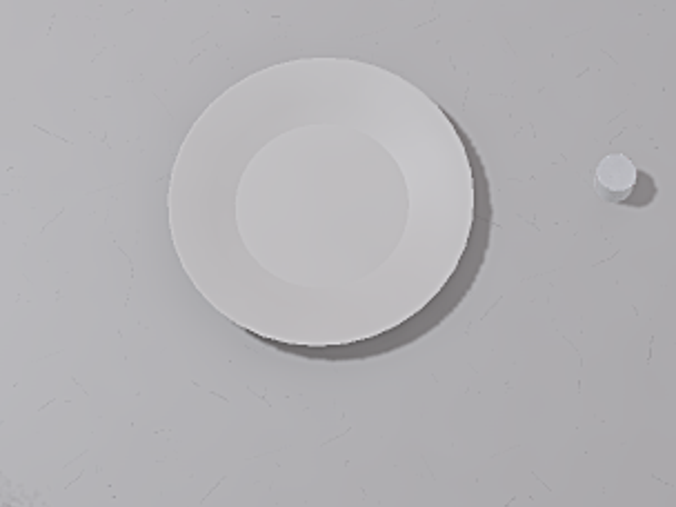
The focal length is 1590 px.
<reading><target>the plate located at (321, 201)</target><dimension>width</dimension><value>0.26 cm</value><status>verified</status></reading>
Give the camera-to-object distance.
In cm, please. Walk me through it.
0.26 cm can't be right, so I'll go by the picture.
Actual size ≈ 25.6 cm
Edge pixels: (170, 202), (472, 202)
Apparent size = 472 - 170 = 302 px
Depth = focal length * actual size / apparent size = 1590 * 25.6 / 302 = 134.8 cm
